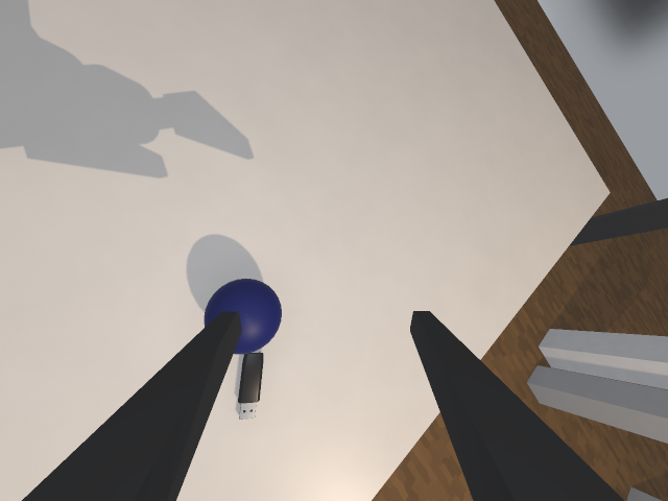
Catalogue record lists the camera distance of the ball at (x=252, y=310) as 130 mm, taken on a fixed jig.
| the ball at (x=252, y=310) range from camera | 130 mm |
